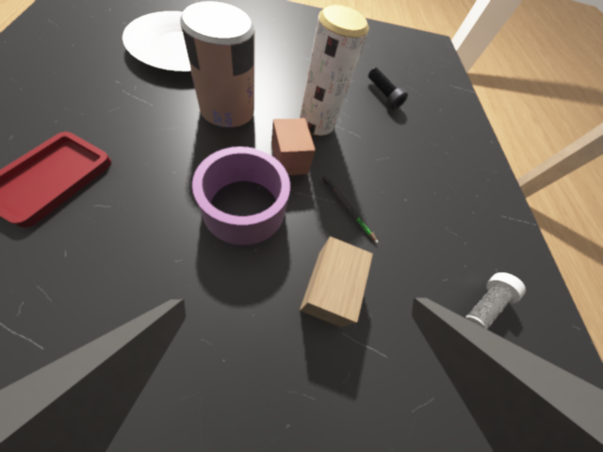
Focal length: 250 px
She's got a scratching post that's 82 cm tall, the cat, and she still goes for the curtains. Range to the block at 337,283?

It's 21.7 cm away.

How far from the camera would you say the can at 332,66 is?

The depth is 26.8 cm.

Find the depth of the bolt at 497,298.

The camera is 26 cm from the bolt at 497,298.

